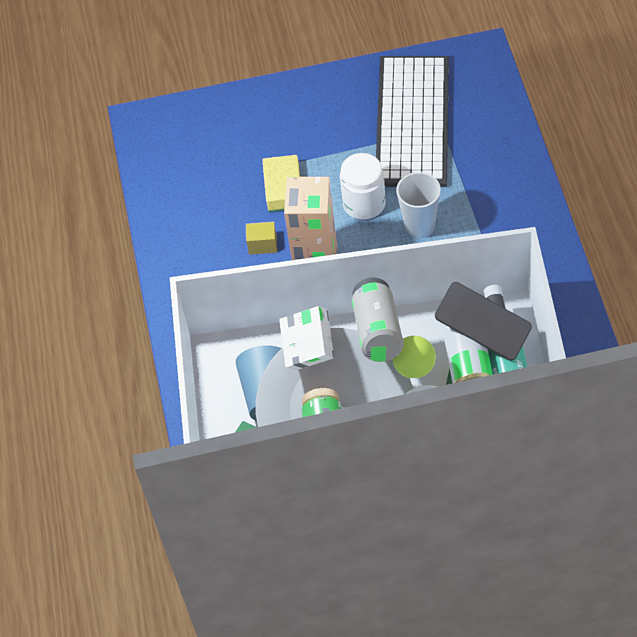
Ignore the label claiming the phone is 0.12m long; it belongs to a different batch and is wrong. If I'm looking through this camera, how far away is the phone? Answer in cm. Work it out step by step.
True span ≈ 14.9 cm
Edge pixels: (442, 298), (523, 343)
Apparent span = sqrt((523 - 442)^2 + (343 - 298)^2) = 93 px
Focal length ≈ 1630 px
Distance = focal length * true span / apparent span = 1630 * 14.9 / 93 = 261.2 cm
